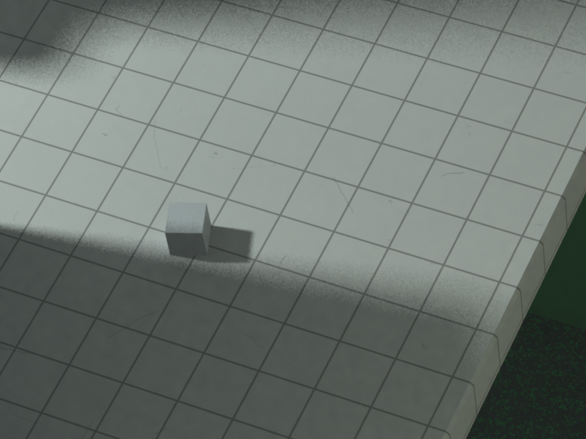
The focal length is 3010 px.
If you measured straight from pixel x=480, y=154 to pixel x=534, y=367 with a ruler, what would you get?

My estimate is 1.07 metres.

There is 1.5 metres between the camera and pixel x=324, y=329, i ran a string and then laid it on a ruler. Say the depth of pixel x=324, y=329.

That's 1.5 metres.

